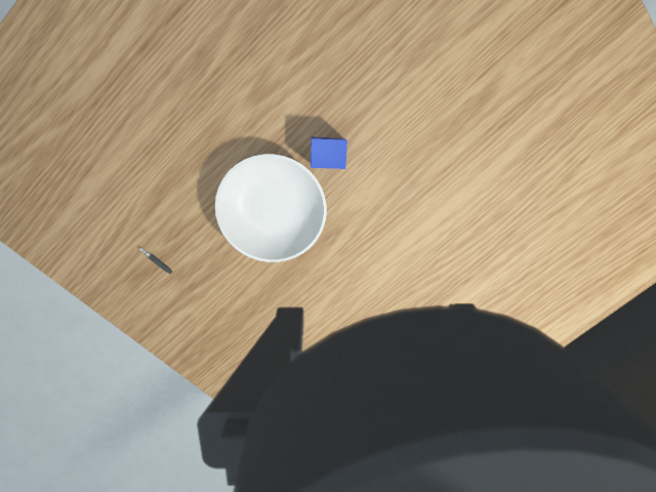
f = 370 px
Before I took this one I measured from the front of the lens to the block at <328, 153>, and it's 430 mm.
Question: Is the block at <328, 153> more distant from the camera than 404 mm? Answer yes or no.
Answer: Yes

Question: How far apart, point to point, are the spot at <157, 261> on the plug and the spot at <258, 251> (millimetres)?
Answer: 141

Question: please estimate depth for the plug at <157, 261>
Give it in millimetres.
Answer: 498

